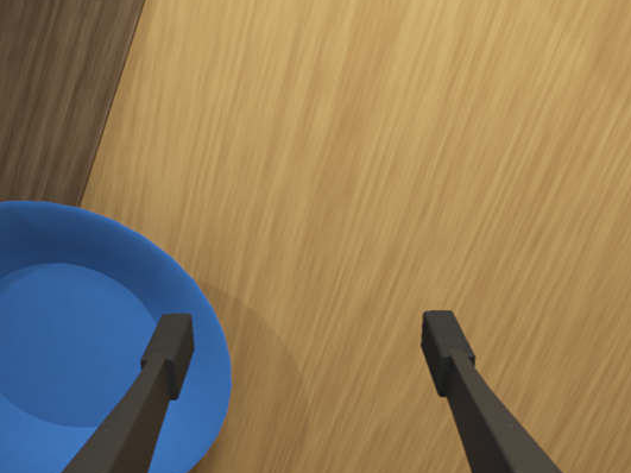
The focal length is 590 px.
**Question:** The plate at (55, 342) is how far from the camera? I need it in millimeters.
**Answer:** 296 millimeters

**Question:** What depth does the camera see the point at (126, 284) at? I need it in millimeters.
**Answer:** 283 millimeters

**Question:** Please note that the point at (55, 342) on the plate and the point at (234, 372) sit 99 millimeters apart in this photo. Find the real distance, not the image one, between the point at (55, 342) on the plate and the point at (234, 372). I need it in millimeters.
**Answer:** 99 millimeters

